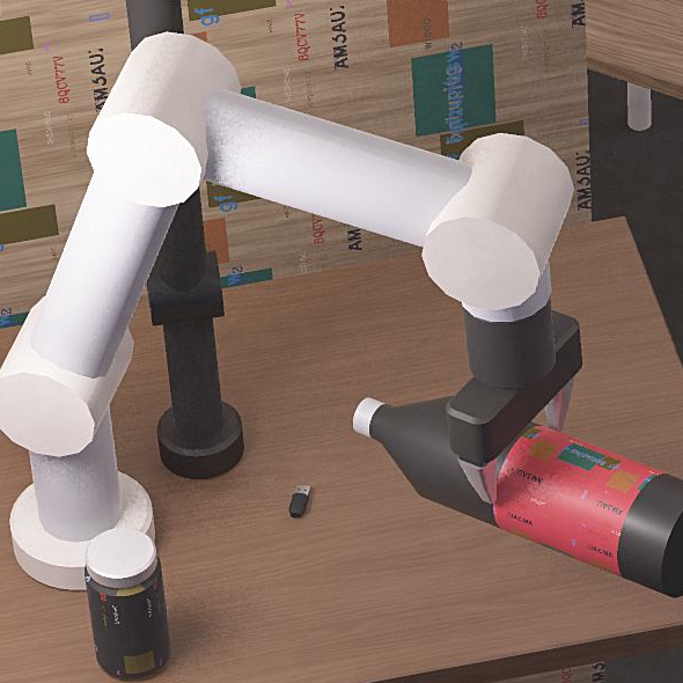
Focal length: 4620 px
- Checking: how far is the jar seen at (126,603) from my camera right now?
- 12.1 feet
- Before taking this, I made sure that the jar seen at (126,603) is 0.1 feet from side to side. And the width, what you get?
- 0.1 feet
